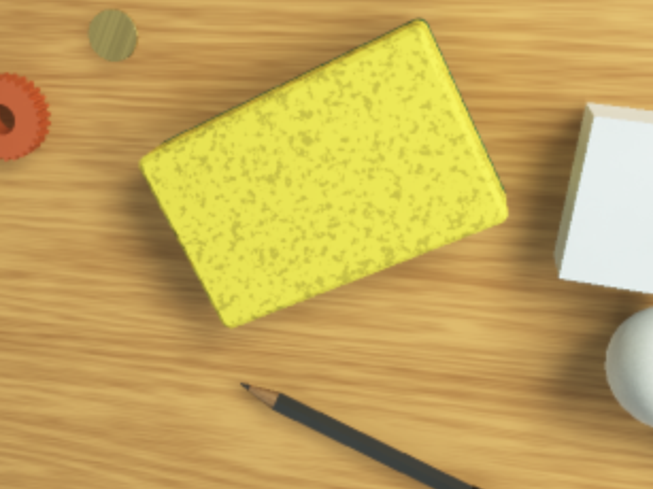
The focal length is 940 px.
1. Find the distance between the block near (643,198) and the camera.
Roughly 31.8 centimeters.
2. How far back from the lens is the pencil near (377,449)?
Roughly 38.2 centimeters.
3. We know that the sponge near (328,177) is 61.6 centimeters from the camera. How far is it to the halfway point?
30.8 centimeters.
